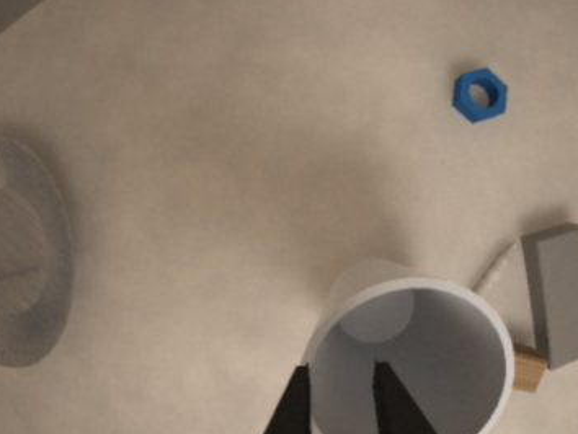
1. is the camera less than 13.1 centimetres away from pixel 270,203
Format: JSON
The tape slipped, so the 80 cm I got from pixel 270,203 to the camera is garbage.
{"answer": false}
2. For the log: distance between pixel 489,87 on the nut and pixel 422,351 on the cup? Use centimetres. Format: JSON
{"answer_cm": 14.2}
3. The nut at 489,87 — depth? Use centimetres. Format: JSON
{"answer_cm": 18.6}
